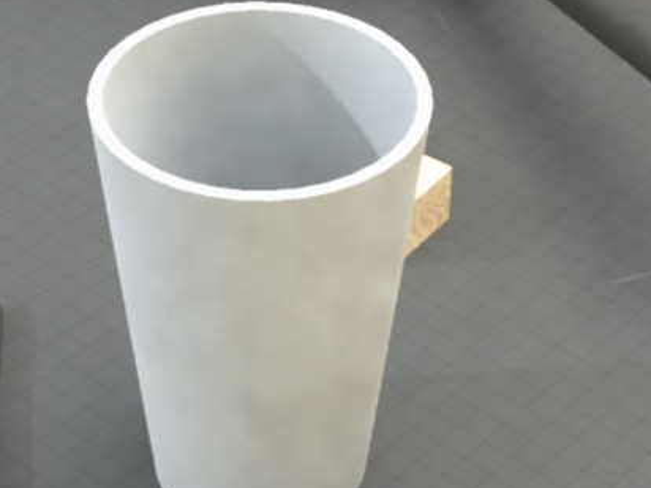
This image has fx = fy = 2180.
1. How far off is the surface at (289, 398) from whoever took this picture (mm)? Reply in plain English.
The surface at (289, 398) has a depth from the camera of 488 mm.
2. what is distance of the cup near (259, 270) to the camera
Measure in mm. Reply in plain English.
Along the camera's viewing axis, the cup near (259, 270) is 458 mm out.
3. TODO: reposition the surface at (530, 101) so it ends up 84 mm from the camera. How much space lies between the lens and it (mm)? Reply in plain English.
The surface at (530, 101) has a depth from the camera of 664 mm.
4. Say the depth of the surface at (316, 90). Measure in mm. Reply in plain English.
Relative to the camera, the surface at (316, 90) sits at a depth of 508 mm.
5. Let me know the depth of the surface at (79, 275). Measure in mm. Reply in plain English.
The camera is separated from the surface at (79, 275) by 596 mm.
